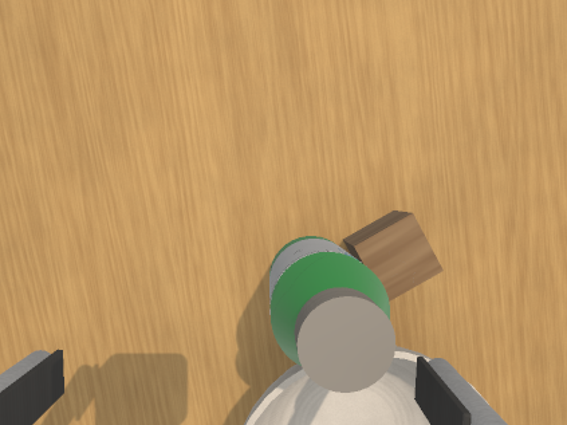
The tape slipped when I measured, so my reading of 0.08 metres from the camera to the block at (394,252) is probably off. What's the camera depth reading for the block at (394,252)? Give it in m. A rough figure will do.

About 0.21 metres

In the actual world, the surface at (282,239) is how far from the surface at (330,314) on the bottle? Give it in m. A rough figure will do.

About 0.11 metres

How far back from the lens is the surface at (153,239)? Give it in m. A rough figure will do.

About 0.24 metres

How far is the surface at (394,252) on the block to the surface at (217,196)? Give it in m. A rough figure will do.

About 0.1 metres

